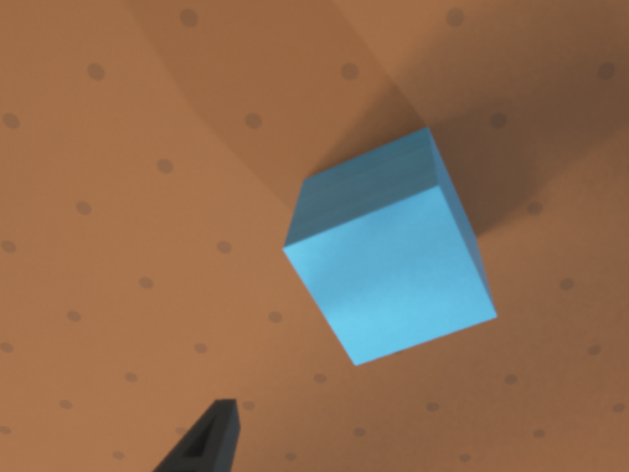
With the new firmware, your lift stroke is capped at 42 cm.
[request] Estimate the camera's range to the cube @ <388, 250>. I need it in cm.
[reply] 14.8 centimeters.
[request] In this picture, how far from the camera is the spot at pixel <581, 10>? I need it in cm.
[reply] 15.4 centimeters.
